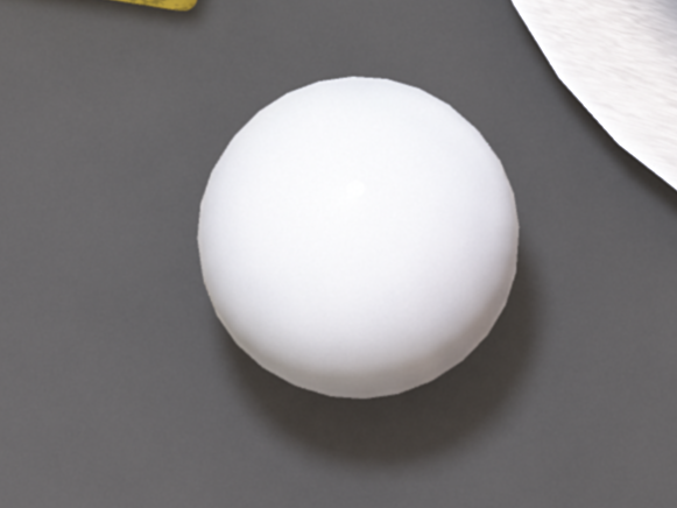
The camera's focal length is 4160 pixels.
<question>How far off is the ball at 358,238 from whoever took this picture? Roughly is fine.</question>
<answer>Its depth is about 83 cm.</answer>
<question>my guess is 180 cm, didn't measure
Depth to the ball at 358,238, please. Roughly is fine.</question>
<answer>83 cm or so.</answer>
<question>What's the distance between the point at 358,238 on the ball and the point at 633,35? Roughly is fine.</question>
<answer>About 10 cm, straight-line.</answer>
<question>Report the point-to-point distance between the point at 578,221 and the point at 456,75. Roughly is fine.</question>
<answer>It's about 4 cm.</answer>
